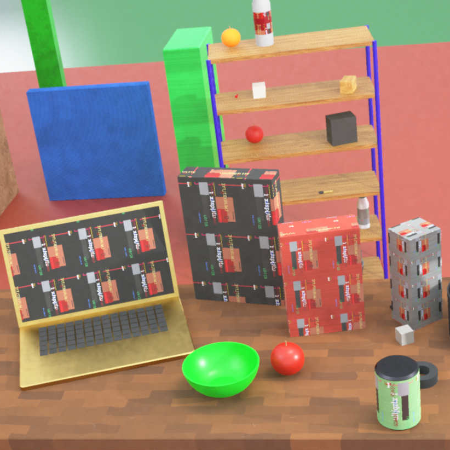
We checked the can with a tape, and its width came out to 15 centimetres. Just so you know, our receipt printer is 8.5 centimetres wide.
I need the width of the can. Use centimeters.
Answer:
15 centimetres
